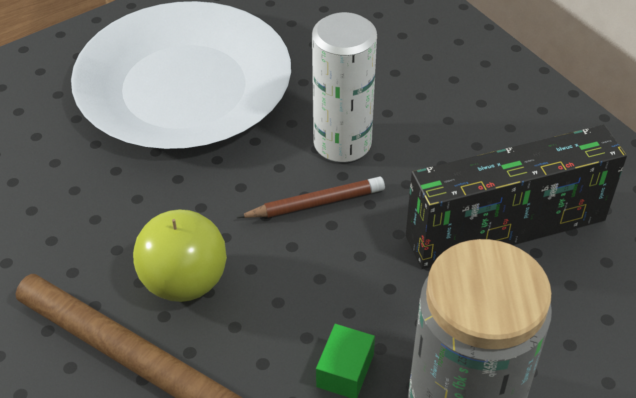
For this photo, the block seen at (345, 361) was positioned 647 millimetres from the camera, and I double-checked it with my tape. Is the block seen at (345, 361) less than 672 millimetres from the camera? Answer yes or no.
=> Yes
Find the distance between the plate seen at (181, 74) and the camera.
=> Along the camera's viewing axis, the plate seen at (181, 74) is 863 millimetres out.
